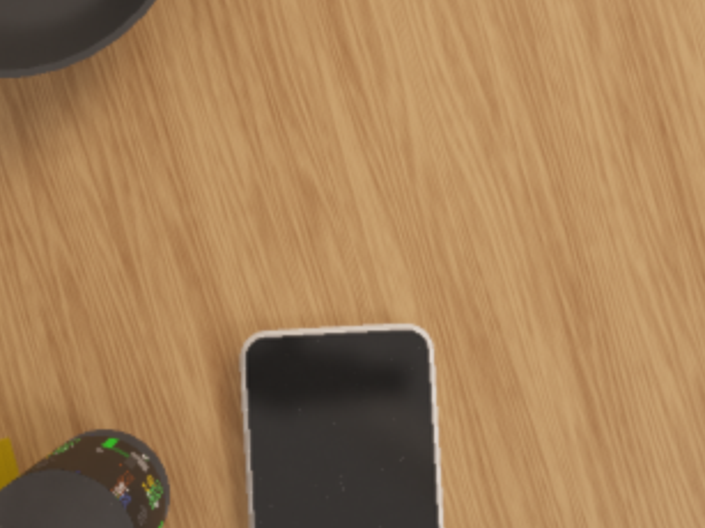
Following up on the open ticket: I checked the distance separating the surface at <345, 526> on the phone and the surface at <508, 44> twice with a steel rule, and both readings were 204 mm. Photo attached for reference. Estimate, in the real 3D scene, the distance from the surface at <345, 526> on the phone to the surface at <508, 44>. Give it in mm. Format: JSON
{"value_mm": 204}
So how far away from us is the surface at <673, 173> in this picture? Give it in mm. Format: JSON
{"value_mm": 355}
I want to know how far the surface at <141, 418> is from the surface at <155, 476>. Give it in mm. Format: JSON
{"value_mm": 30}
